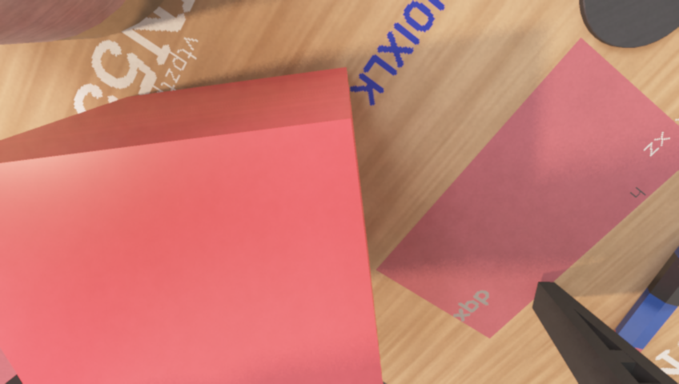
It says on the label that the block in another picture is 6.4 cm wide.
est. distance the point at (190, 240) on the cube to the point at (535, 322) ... 10.9 cm
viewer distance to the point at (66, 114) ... 9.3 cm
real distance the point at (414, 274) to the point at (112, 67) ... 9.2 cm
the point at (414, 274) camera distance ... 11.1 cm
